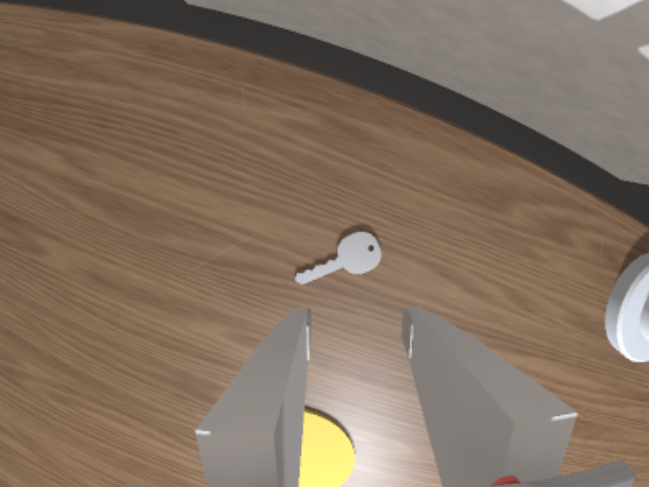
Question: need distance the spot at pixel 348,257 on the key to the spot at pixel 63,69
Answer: 0.241 m

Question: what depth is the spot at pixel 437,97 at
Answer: 1.084 m

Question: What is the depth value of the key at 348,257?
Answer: 0.26 m

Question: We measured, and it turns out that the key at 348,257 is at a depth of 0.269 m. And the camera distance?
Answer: 0.269 m

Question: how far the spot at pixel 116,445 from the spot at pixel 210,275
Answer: 0.203 m

